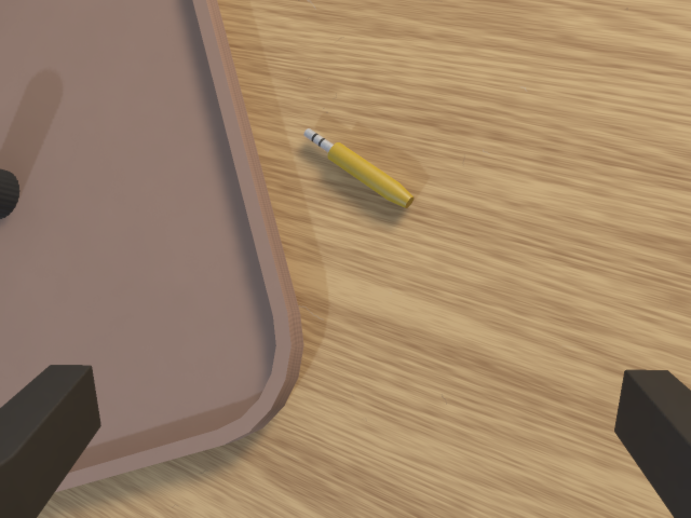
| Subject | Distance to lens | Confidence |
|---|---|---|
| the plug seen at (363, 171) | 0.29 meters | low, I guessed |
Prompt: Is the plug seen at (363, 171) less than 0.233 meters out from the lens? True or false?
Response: True.

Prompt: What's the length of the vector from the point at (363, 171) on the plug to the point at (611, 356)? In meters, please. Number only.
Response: 0.098

